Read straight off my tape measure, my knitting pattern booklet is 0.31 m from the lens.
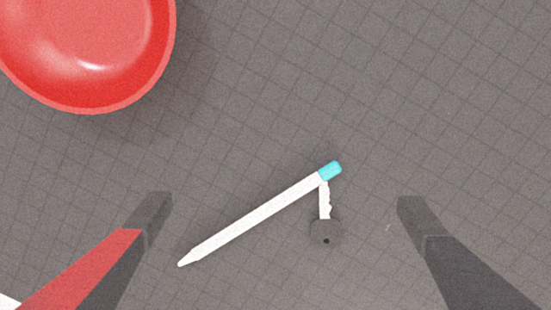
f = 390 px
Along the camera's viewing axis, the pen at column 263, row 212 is 0.252 m out.
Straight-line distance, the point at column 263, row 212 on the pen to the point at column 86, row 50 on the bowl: 0.145 m.
